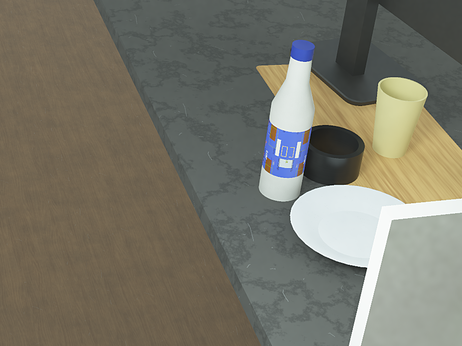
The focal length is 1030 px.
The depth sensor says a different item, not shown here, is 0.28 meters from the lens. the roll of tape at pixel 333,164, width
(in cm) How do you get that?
Depth ≈ 150.3 cm
Endpoints: (308, 151), (361, 161)
Size in the image = √((361 − 308)² + (161 − 151)²) = 54 px
Physical size = depth × size in the image ÷ focal length = 150.3 × 54 ÷ 1030 = 7.9 cm
